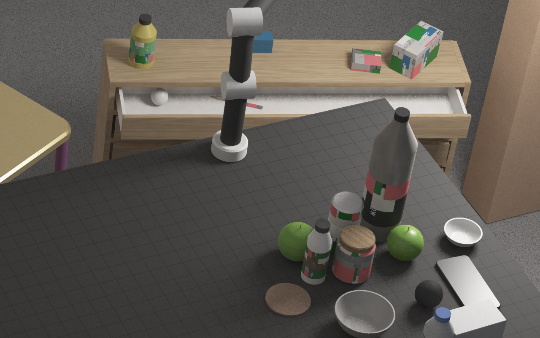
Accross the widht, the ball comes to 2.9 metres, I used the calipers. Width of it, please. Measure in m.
About 0.06 metres, going by the photo. Is 2.9 metres a typo?
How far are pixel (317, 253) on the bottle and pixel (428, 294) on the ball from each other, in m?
~0.24 metres
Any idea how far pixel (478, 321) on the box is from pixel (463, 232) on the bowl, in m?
~0.33 metres
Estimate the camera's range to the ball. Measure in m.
~4.09 metres
